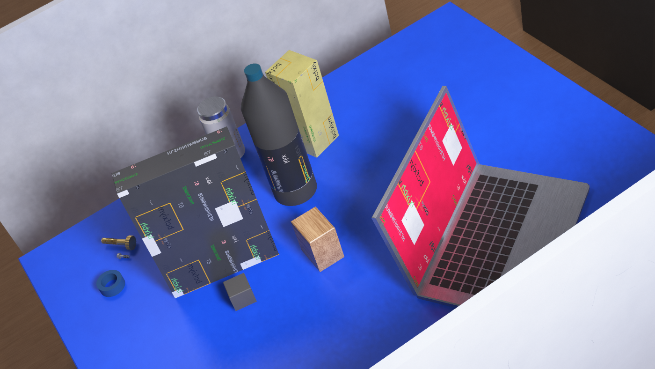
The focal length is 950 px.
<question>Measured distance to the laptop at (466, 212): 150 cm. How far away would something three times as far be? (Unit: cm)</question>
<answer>That would be 450 cm.</answer>
